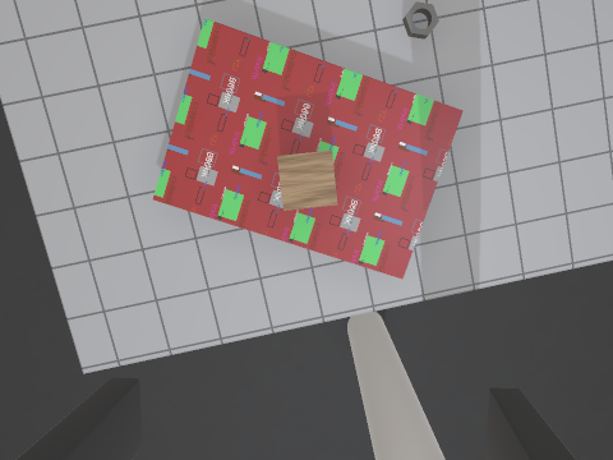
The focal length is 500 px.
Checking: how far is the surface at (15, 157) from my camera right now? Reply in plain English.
Maybe 45.2 inches.
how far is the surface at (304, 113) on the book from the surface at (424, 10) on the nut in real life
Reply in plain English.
5.4 inches or so.
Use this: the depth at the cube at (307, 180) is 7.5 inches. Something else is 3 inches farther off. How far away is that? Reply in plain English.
That would be 10.5 inches.
